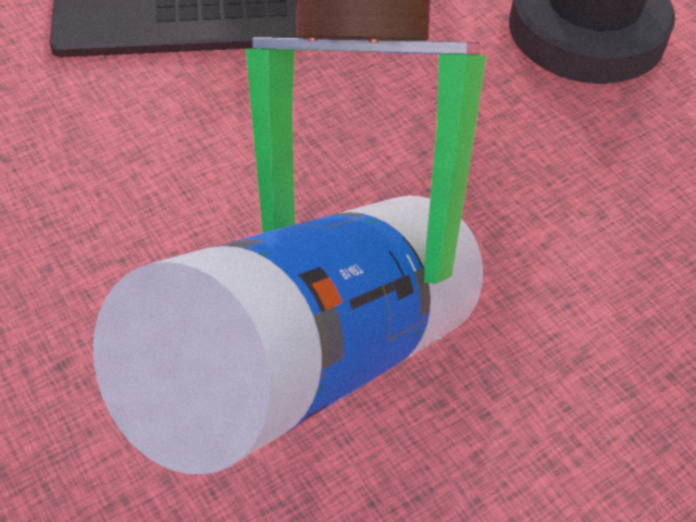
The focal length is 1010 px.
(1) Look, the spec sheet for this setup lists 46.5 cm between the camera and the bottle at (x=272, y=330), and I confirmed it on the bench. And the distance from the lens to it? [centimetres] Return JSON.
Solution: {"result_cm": 46.5}
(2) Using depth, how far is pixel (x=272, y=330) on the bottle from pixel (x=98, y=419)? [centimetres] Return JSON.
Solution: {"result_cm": 33.3}
